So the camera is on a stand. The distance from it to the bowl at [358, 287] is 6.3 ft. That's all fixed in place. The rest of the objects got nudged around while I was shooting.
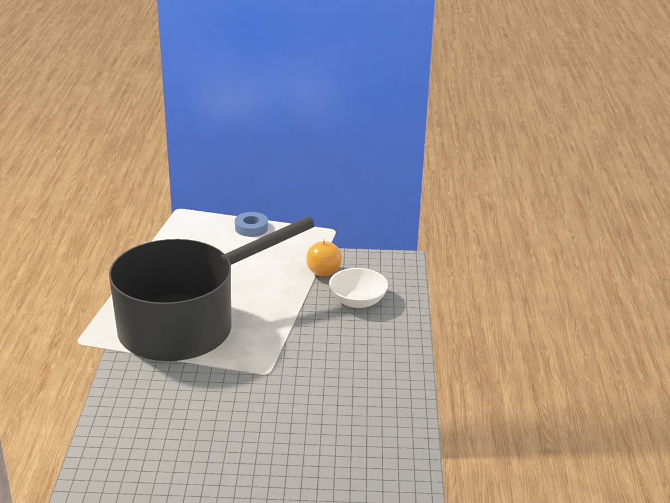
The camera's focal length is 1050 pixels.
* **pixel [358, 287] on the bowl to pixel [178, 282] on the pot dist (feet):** 1.1
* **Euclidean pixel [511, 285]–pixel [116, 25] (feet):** 9.9
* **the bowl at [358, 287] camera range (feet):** 6.3
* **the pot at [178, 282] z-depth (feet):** 6.2
